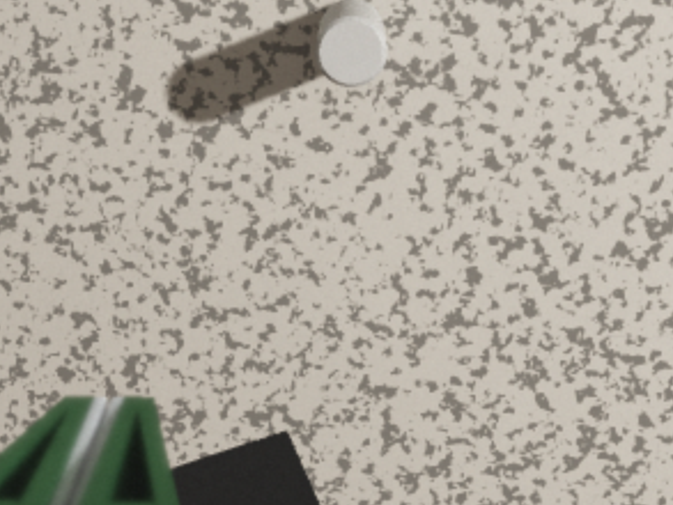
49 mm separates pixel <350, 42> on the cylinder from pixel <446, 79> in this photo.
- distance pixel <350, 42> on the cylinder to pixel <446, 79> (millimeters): 49
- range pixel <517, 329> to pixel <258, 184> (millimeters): 87
